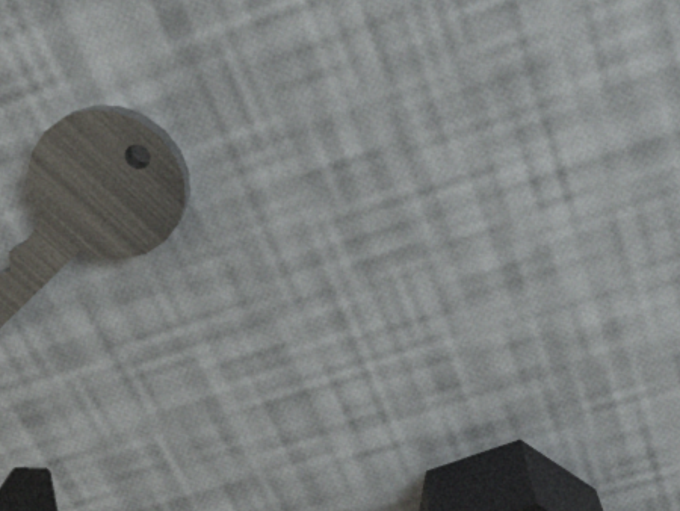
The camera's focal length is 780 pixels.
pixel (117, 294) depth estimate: 13.6 cm
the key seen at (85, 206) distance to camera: 12.6 cm
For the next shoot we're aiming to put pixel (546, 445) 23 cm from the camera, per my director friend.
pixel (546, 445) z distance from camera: 14.4 cm
